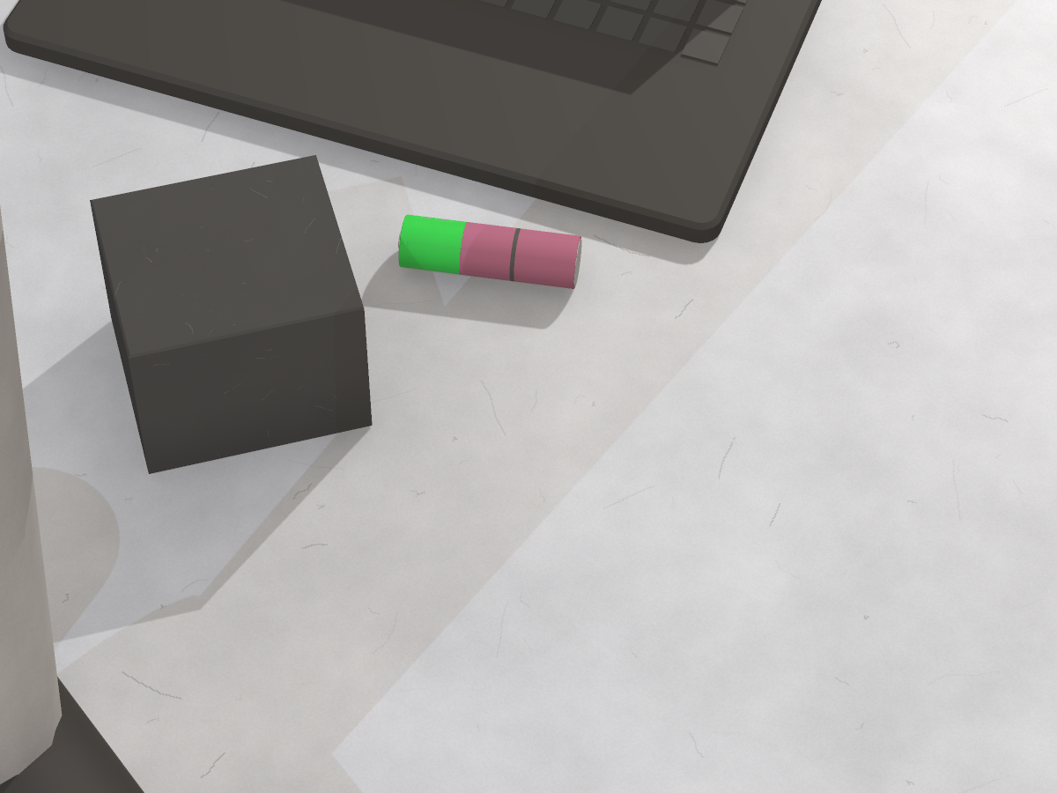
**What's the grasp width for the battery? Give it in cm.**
2.1 cm wide.

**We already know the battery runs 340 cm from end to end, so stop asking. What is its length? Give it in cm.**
About 7.2 cm, going by the photo. Is 340 cm a typo?

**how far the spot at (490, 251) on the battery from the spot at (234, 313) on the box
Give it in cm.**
12.9 cm

